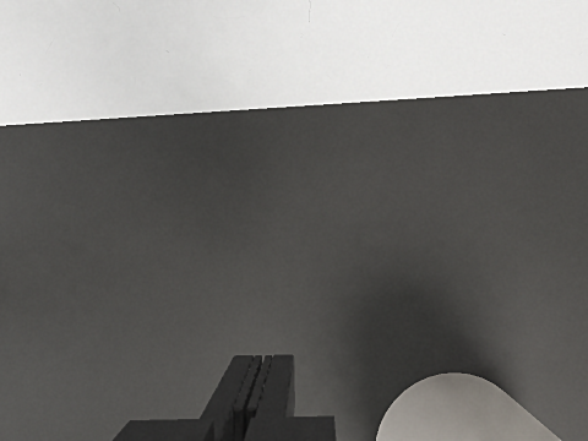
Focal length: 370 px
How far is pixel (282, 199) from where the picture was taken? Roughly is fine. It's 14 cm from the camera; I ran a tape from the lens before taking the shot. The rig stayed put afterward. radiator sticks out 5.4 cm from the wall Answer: 14 cm
